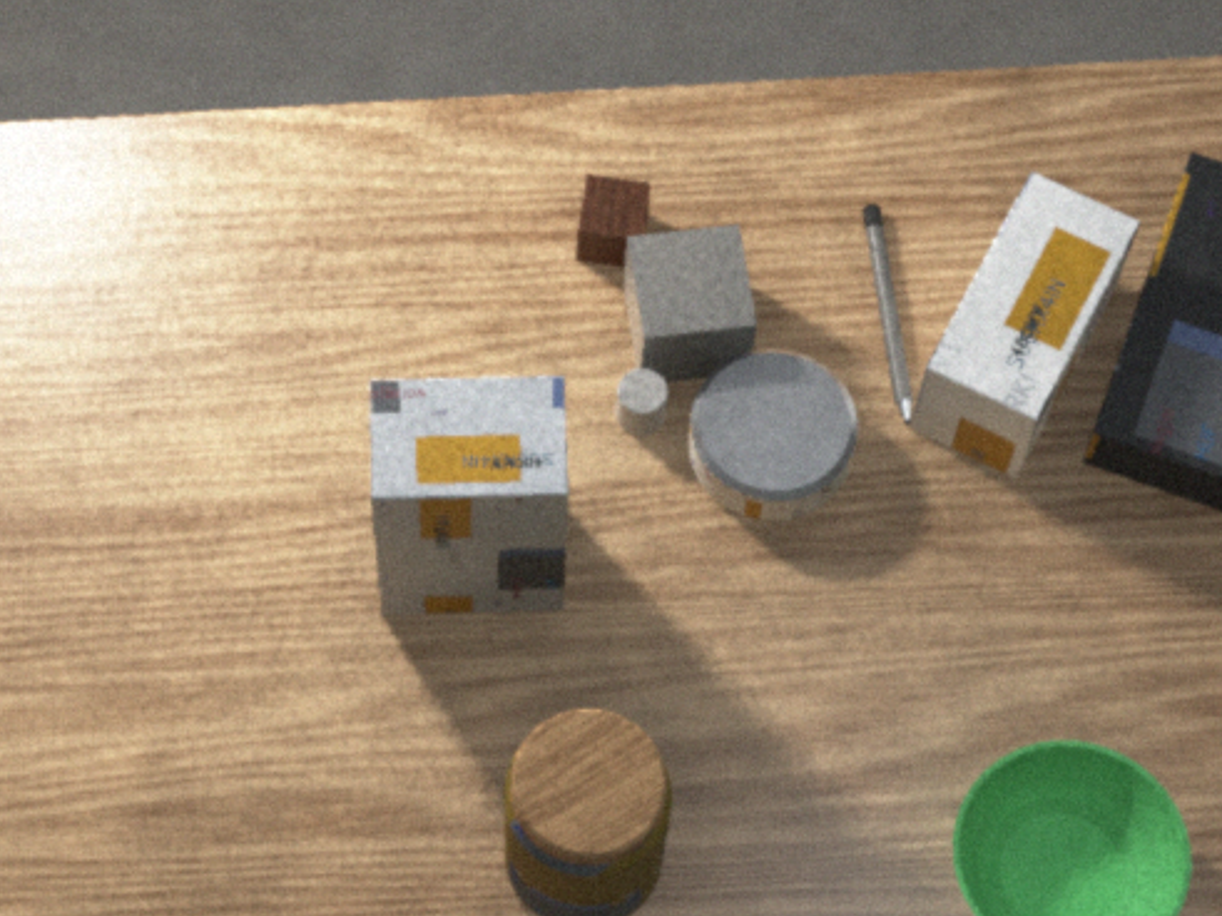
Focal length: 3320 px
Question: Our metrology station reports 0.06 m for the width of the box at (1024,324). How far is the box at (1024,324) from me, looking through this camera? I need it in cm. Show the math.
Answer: True span = 6.0 cm (from the question)
Endpoints: (967, 294), (1079, 353)
Span in pixels = sqrt((1079 - 967)**2 + (353 - 294)**2) = 127 px
Distance from the camera = focal length * true span / span in pixels = 3320 * 6.0 / 127 = 156.9 cm
